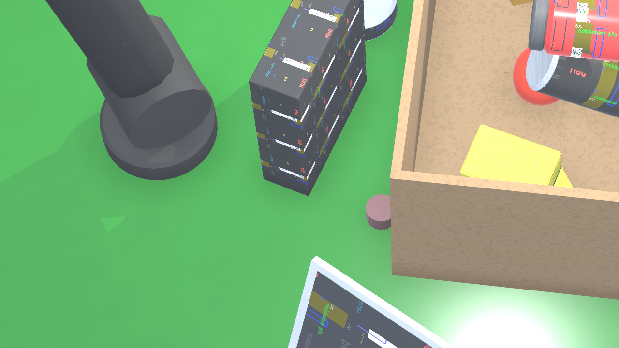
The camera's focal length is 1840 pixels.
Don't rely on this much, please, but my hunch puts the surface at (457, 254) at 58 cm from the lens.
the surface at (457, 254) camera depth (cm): 185
